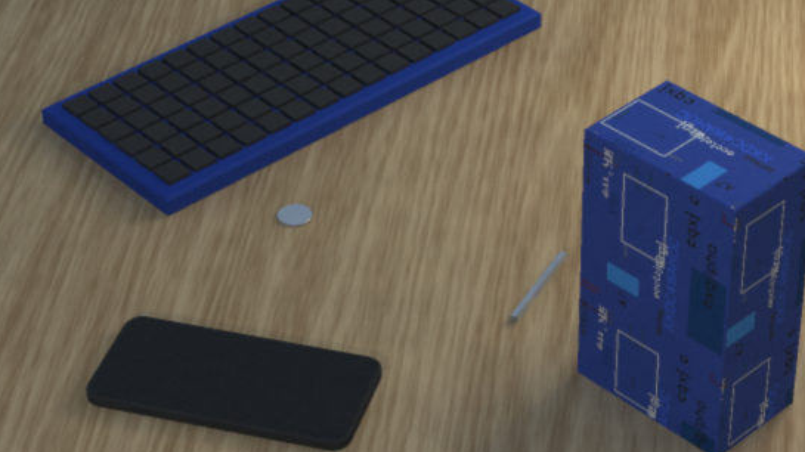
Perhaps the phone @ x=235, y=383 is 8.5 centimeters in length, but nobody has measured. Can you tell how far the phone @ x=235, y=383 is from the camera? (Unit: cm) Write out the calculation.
Actual size ~ 14.7 cm
Endpoints: (105, 357), (366, 407)
Size in the image = sqrt((366 - 105)**2 + (407 - 357)**2) = 266 px
Focal length ~ 2350 px
Distance = focal length * actual size / size in the image = 2350 * 14.7 / 266 = 129.9 cm
